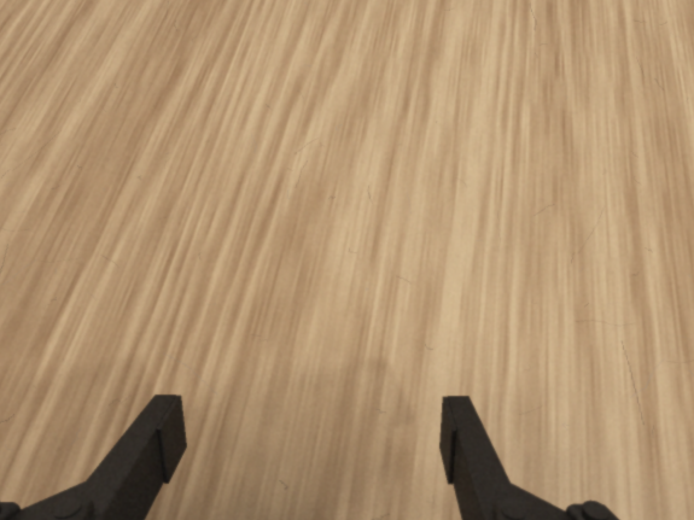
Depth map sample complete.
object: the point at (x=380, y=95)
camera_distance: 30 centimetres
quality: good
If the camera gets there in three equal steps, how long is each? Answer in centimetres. 10
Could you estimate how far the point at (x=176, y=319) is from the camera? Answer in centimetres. 24.1
